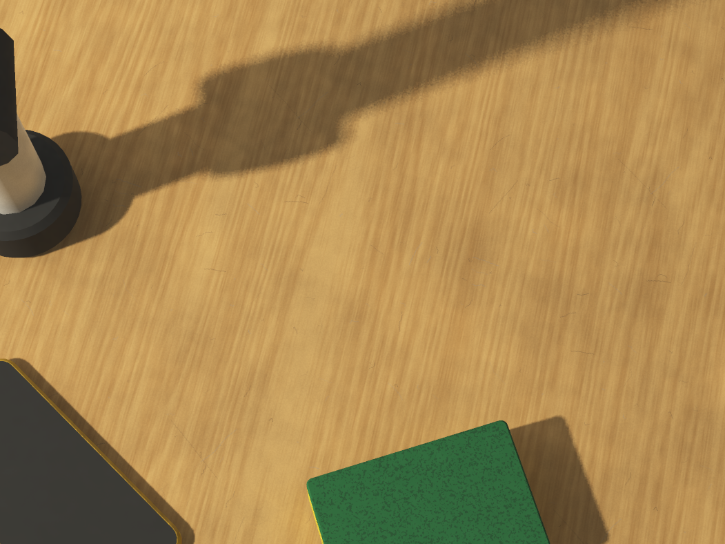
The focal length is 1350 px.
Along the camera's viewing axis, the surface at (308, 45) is 844 mm out.
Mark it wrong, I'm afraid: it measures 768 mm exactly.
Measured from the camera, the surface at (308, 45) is 768 mm away.
